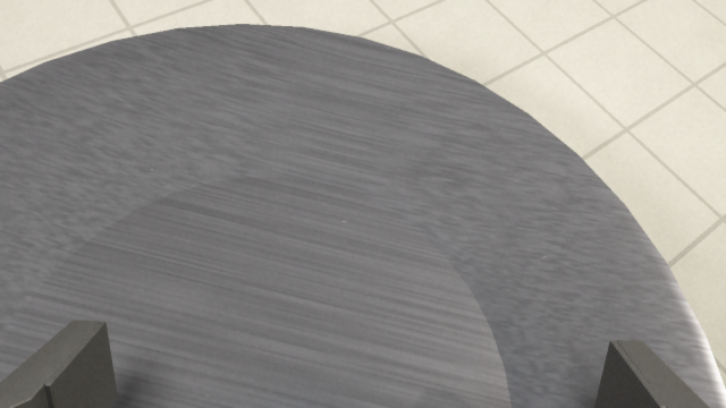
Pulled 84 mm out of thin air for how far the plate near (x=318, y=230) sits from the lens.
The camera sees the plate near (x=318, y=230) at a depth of 130 mm.
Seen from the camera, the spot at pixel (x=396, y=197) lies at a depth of 135 mm.
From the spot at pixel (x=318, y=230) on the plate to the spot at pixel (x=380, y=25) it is 83 mm.
